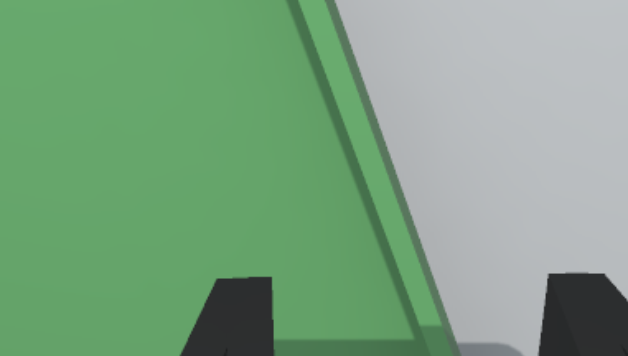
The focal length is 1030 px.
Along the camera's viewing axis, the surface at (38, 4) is 5 in out.
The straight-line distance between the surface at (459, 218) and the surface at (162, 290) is 1.7 in.
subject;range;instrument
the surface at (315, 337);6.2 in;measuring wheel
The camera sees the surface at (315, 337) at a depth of 6.2 in.
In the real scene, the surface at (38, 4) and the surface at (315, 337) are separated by 2.5 in, point to point.
